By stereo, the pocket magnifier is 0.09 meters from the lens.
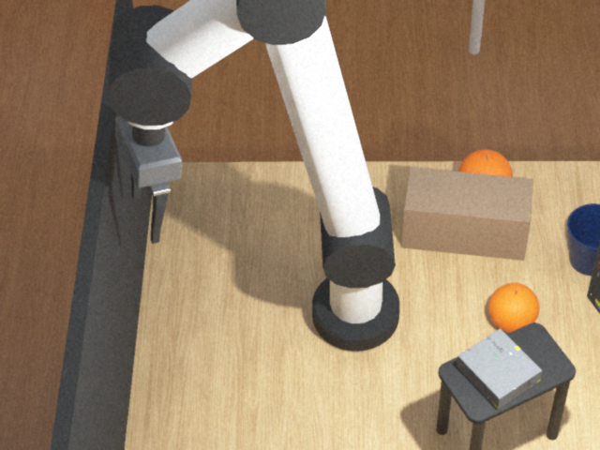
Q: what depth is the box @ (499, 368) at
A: 1.8 meters
